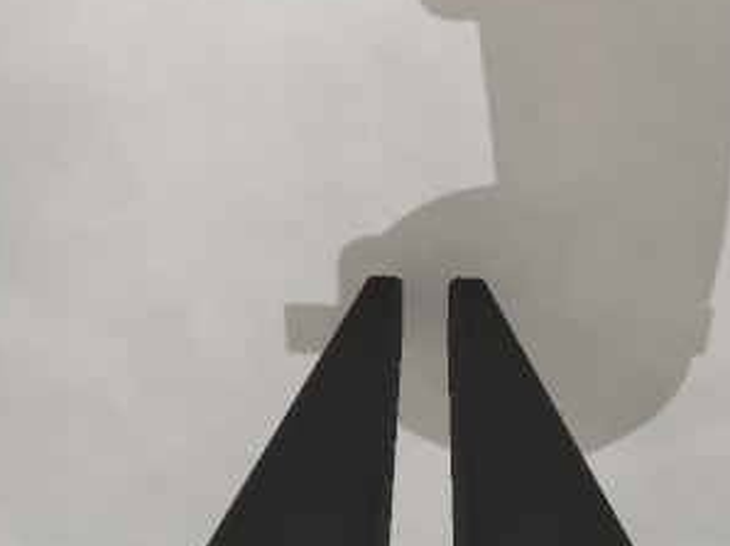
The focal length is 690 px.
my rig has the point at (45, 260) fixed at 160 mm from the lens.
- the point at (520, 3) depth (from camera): 123 mm
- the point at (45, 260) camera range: 160 mm
